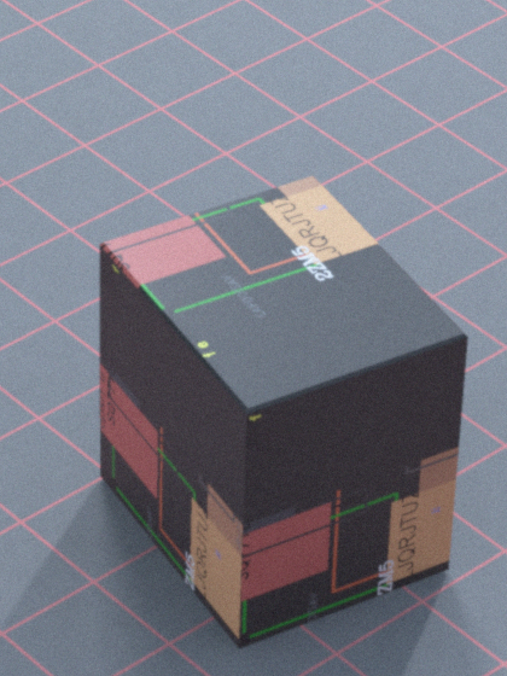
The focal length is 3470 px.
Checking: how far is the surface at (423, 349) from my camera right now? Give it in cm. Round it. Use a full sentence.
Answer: The surface at (423, 349) is at a depth of 79 centimetres.
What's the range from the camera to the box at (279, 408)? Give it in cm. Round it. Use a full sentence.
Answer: Seen from the camera, the box at (279, 408) lies at a depth of 78 centimetres.
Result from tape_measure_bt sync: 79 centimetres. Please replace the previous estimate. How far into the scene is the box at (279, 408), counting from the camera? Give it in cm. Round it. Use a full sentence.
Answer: Relative to the camera, the box at (279, 408) sits at a depth of 79 centimetres.
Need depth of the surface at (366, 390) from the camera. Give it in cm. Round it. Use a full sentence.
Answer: In camera coordinates, the surface at (366, 390) has a depth of 80 centimetres.
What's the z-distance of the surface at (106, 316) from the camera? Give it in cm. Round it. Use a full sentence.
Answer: The distance from the camera to the surface at (106, 316) is 84 centimetres.
